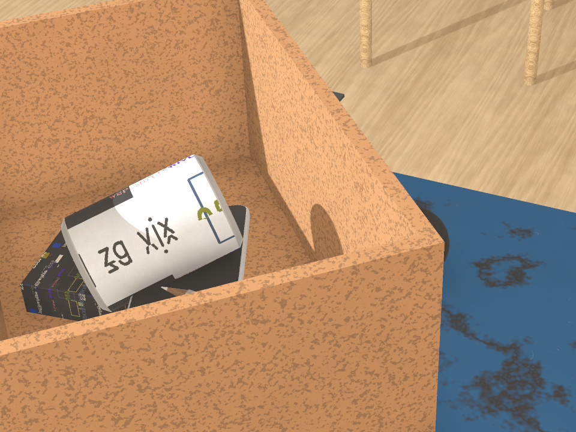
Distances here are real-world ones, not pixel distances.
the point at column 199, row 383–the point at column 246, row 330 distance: 4 centimeters
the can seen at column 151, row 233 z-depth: 76 centimeters
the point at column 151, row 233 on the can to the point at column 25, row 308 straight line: 16 centimeters
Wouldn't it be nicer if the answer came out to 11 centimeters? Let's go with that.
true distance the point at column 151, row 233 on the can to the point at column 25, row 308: 16 centimeters
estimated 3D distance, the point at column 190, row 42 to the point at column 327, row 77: 170 centimeters
